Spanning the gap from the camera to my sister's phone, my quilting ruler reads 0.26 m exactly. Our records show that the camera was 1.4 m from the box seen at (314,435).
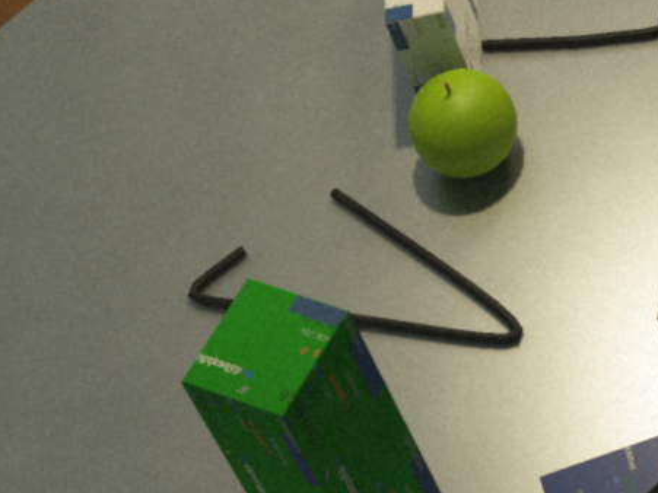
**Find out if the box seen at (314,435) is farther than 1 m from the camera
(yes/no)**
Yes.

